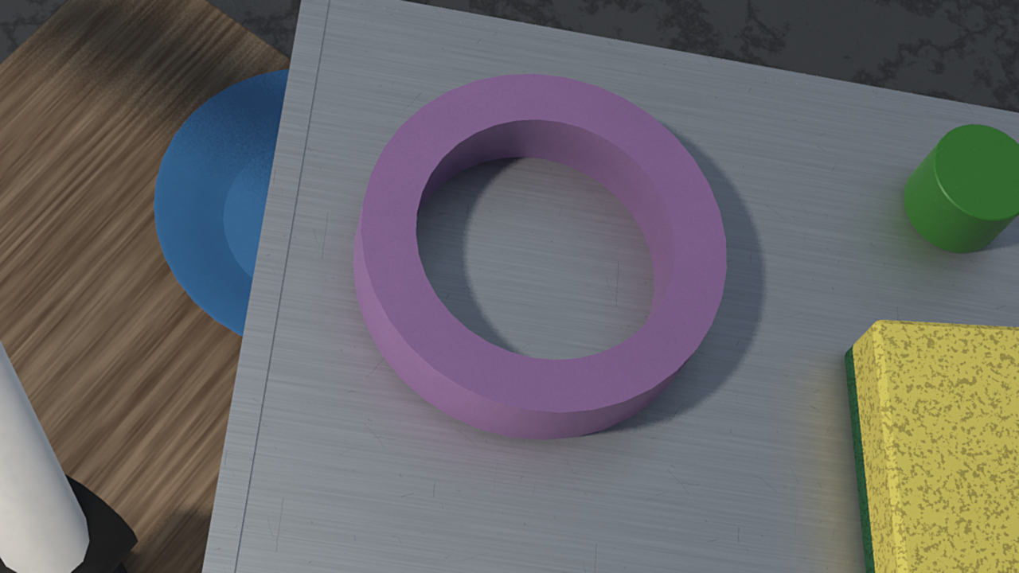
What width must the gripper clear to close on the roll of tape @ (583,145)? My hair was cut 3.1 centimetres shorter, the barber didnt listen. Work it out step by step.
Depth ≈ 50.2 cm
Opposite edges: (361, 210), (718, 304)
Apparent size = √((718 − 361)² + (304 − 210)²) = 369 px
Focal length ≈ 1760 px
True size = depth × apparent size ÷ focal length = 50.2 × 369 ÷ 1760 = 10.5 cm
